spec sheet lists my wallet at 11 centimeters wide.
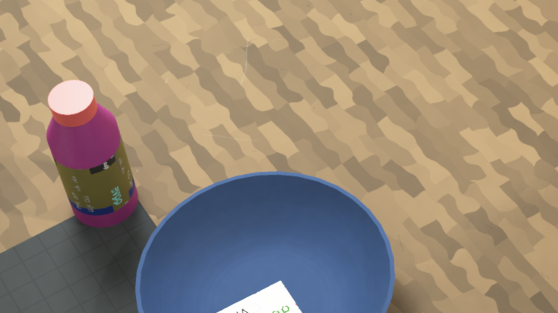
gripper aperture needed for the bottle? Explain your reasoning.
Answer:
Distance from the camera: about 94.2 cm
Edge pixels: (55, 164), (122, 142)
Apparent span = sqrt((122 - 55)^2 + (164 - 142)^2) = 71 px
Focal length: about 1370 px
Real span = distance from the camera * apparent span / focal length = 94.2 * 71 / 1370 = 4.9 cm
